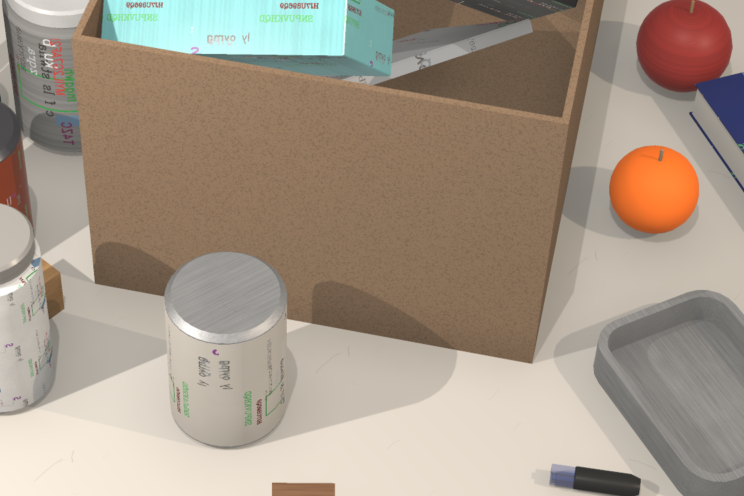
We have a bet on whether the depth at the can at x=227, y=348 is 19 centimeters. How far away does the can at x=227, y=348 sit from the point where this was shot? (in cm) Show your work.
Real span ≈ 7.2 cm
Opposite edges: (167, 349), (286, 349)
Span in the image = 286 − 167 = 119 px
Focal length ≈ 1980 px
Distance = focal length × real span / span in the image = 1980 × 7.2 / 119 = 119.8 cm
